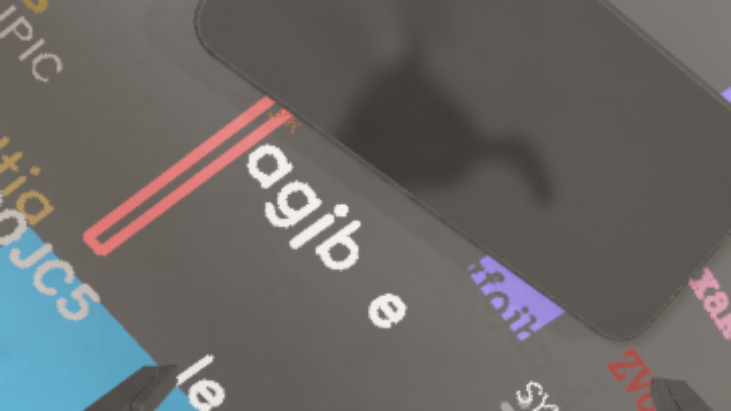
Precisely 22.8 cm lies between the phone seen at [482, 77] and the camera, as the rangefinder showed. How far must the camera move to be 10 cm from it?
12.8 cm
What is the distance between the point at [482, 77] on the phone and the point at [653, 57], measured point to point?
5.9 cm
